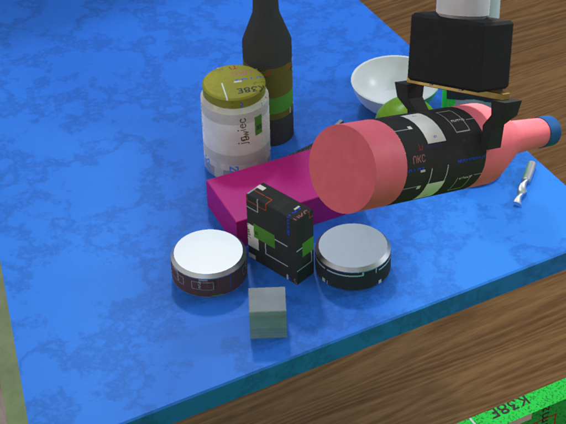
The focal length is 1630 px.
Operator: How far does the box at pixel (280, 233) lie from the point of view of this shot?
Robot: 179 cm.
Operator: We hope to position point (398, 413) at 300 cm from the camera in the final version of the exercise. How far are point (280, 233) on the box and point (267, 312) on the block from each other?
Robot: 11 cm.
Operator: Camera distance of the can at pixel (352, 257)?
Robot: 180 cm.
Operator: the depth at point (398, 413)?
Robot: 275 cm.
